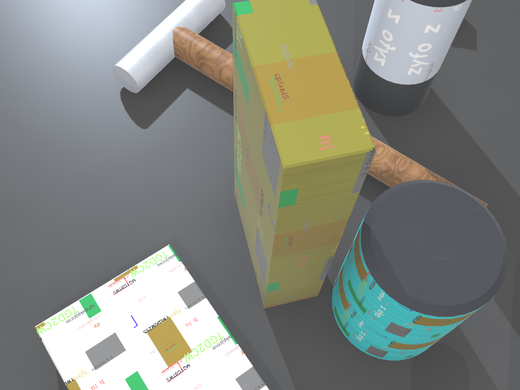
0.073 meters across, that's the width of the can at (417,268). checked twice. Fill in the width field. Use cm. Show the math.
True span = 7.3 cm (your figure)
No estimate is needed, so the answer is 7.3 cm.
